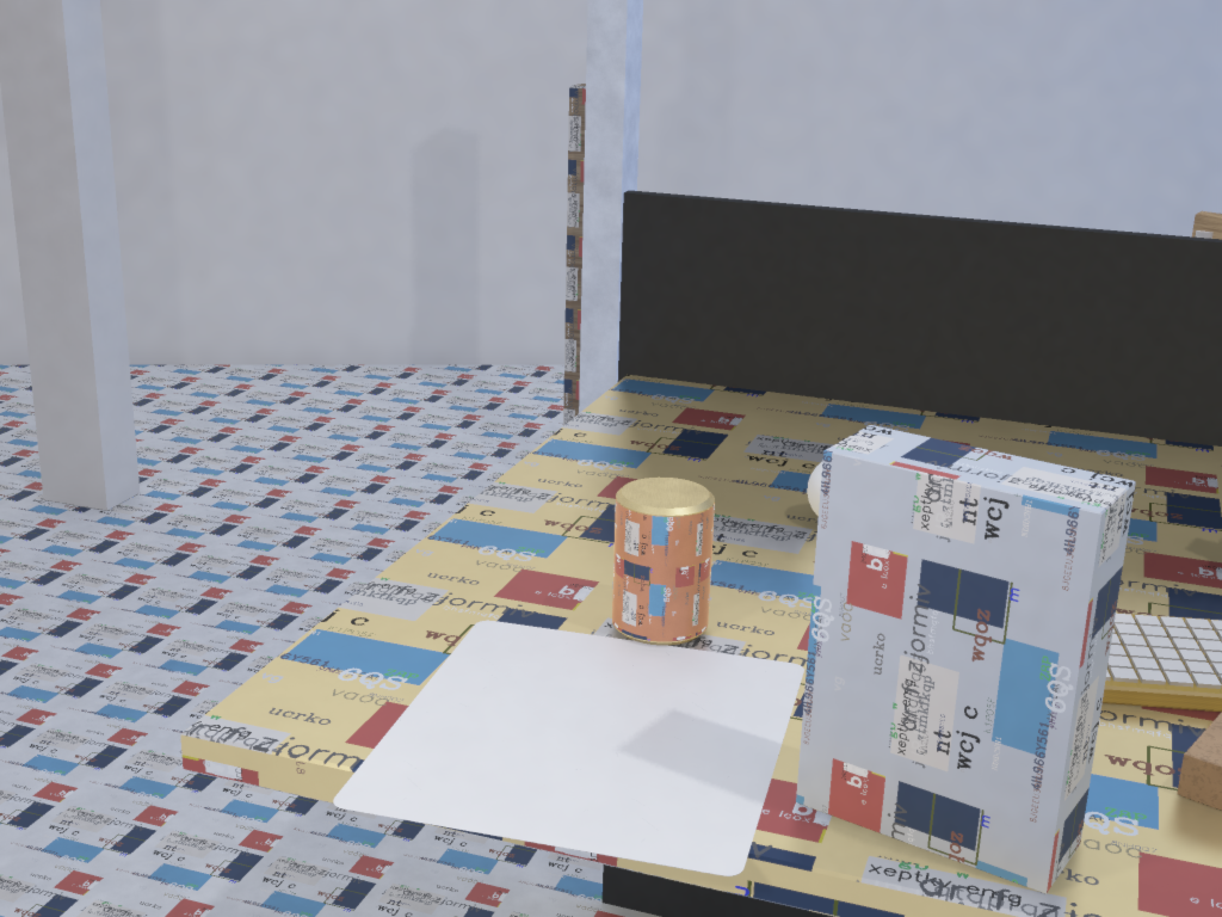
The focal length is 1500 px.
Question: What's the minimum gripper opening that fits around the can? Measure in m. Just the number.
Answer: 0.072

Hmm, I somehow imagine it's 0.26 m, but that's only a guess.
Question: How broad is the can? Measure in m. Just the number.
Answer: 0.072

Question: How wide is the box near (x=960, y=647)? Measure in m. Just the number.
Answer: 0.166

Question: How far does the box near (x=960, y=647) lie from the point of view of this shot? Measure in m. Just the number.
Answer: 0.831

